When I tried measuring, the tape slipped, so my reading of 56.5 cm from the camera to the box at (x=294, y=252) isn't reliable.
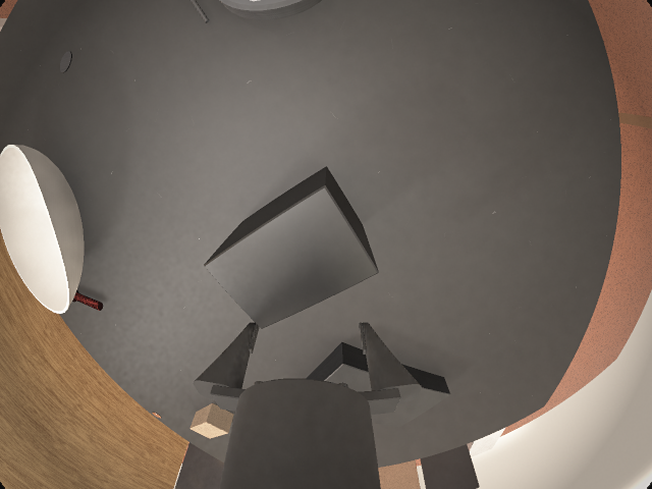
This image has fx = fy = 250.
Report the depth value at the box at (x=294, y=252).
11.7 cm
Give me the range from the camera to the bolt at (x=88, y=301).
21.8 cm
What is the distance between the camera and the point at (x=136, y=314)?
23.5 cm
